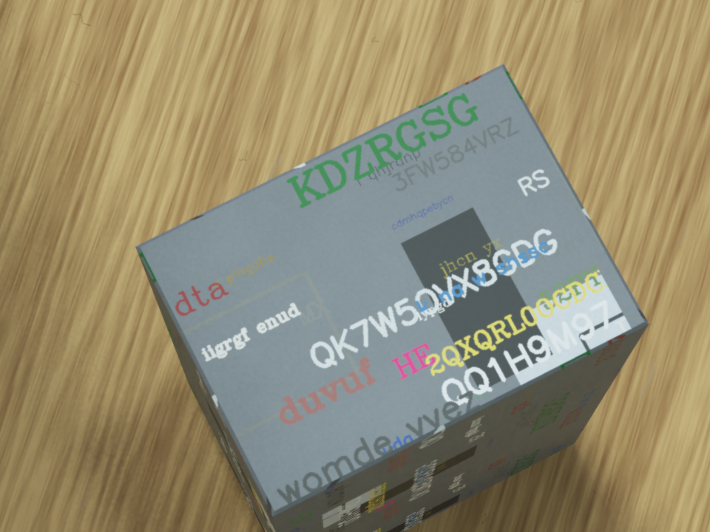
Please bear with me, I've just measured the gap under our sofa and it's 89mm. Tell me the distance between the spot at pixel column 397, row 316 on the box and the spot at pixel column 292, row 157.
around 192mm
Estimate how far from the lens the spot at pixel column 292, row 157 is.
around 682mm
